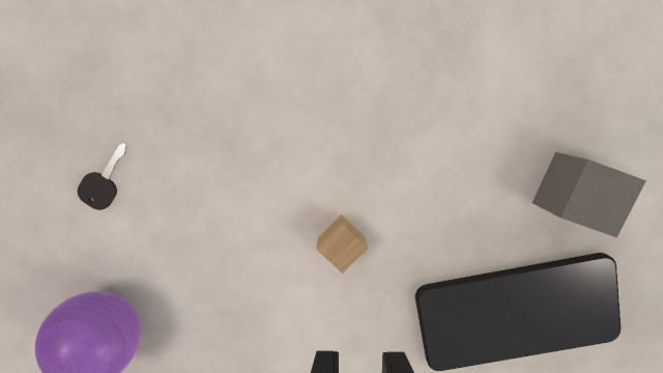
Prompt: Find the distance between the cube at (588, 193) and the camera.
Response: 27.1 centimeters

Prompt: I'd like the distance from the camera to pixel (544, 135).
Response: 30.5 centimeters

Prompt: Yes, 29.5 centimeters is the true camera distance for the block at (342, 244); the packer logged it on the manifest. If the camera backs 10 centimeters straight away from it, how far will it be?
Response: 39.5 centimeters

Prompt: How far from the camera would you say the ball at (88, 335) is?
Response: 27.6 centimeters

